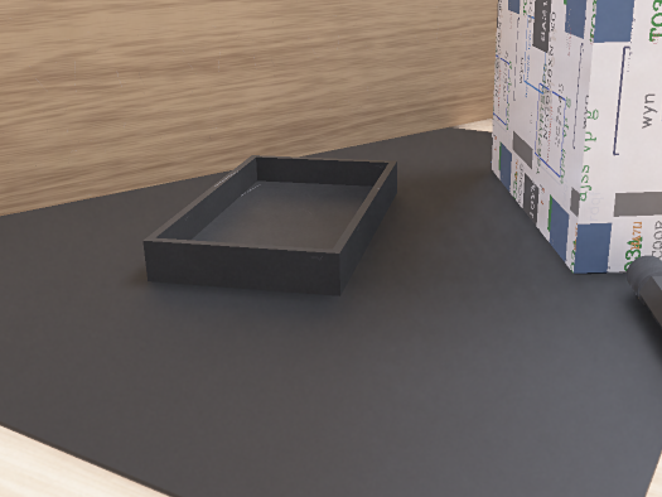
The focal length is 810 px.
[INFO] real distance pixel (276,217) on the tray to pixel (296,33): 4 in
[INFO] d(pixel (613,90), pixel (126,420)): 5.7 in
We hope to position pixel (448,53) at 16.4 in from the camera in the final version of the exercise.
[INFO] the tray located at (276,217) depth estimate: 10.6 in
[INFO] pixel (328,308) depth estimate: 8.3 in
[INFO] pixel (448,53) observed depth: 15.2 in
